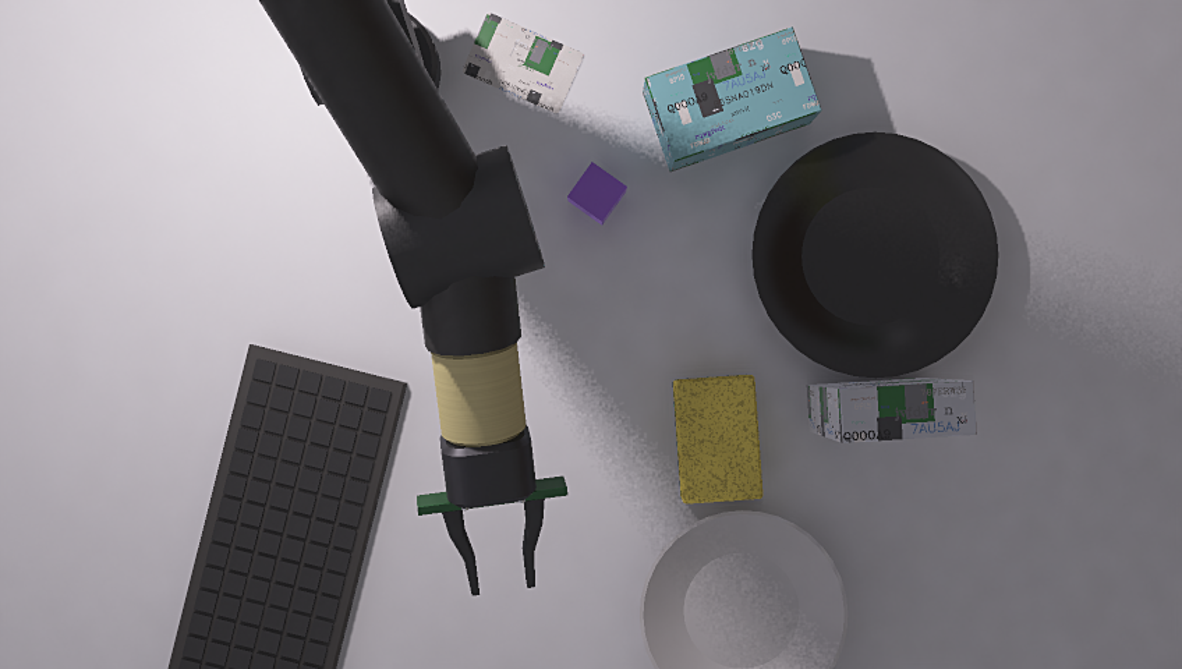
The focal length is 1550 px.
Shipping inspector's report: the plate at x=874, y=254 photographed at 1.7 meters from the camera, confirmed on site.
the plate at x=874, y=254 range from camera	1.7 meters
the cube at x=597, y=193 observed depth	1.7 meters
